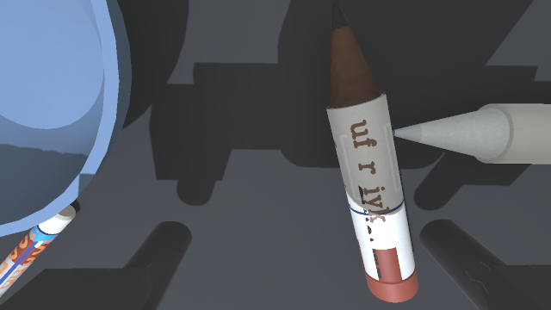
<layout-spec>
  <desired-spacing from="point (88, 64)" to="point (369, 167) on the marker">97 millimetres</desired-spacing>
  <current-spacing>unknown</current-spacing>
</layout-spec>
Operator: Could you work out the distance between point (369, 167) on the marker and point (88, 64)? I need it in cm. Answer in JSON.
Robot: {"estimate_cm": 9.4}
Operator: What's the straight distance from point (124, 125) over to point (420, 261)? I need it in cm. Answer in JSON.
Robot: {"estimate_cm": 12.5}
